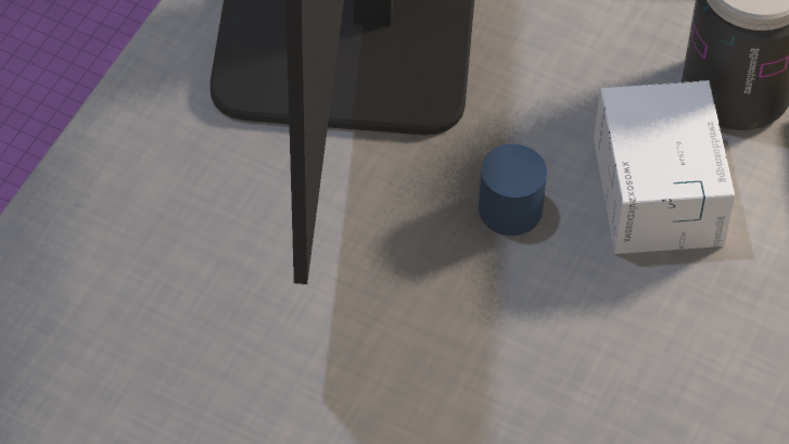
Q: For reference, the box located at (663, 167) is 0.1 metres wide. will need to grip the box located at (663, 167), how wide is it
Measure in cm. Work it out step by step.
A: Physical size ≈ 10.0 cm (from the question)
No estimate is needed, so the answer is 10.0 cm.
